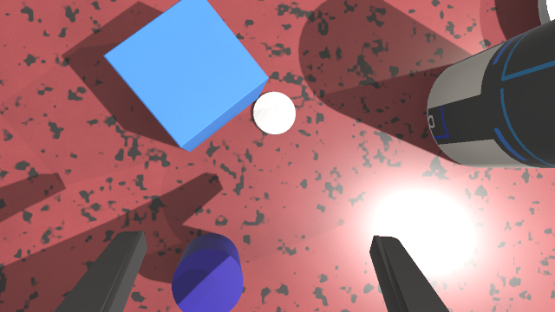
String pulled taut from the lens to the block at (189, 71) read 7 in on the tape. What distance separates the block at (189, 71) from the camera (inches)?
It's 7 in, as stated.
